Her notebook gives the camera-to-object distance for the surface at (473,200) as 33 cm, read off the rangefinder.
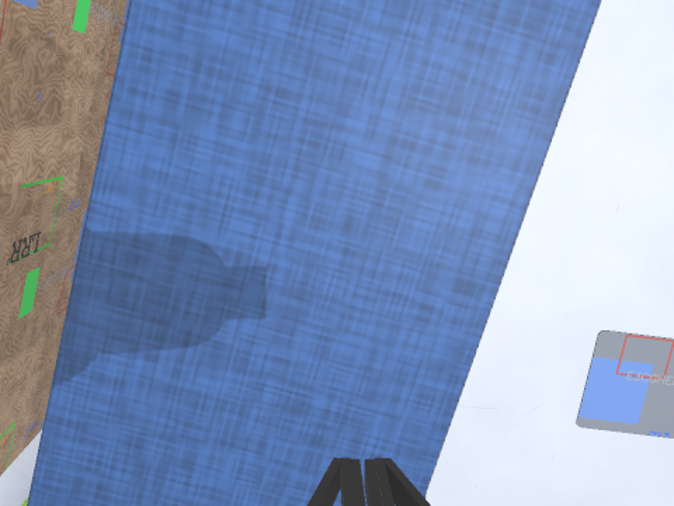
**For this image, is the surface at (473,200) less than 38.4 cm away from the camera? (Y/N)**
Y

